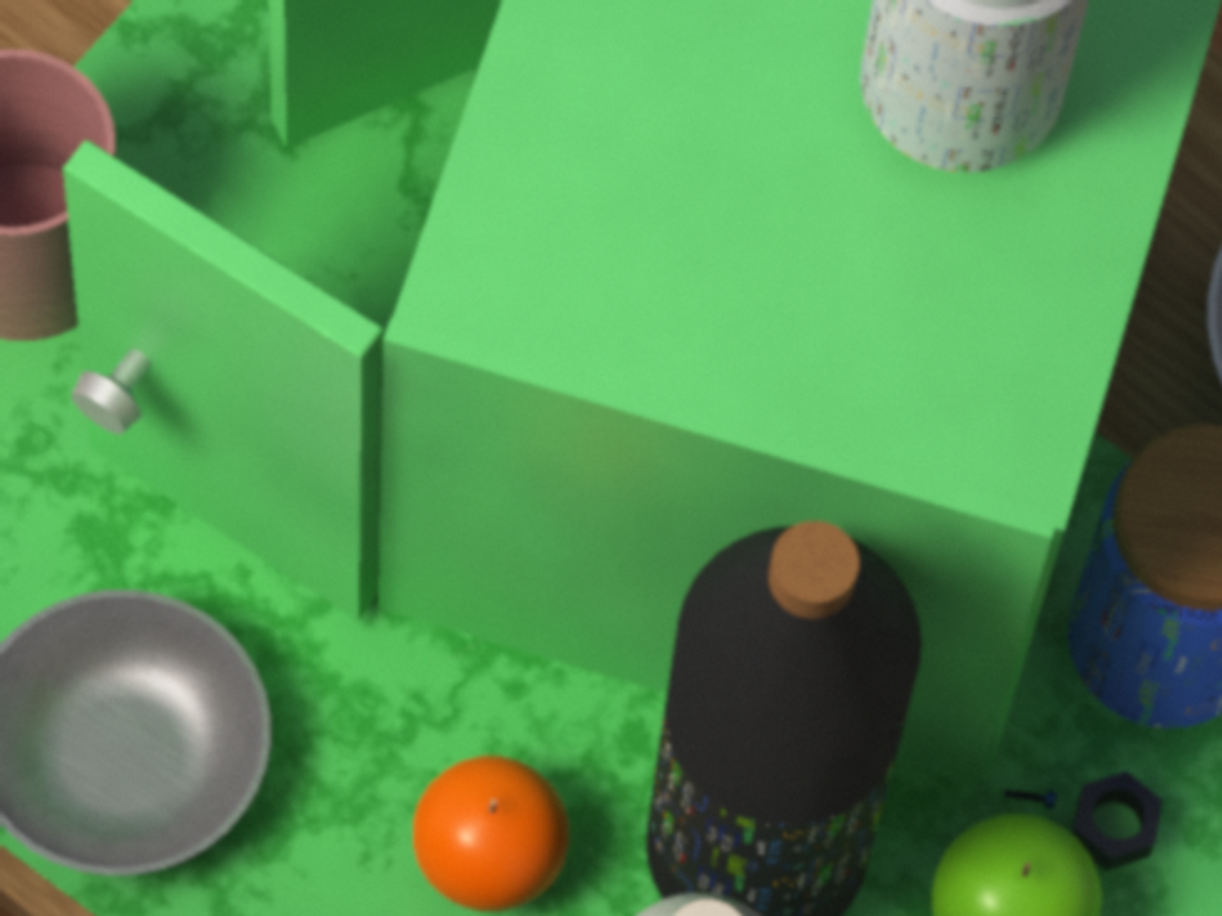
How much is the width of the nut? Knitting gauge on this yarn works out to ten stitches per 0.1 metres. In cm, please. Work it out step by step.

Depth ≈ 241.8 cm
Opposite edges: (1075, 814), (1156, 827)
Size in the image = √((1156 − 1075)² + (827 − 814)²) = 82 px
Focal length ≈ 6170 px
True size = depth × size in the image ÷ focal length = 241.8 × 82 ÷ 6170 = 3.2 cm
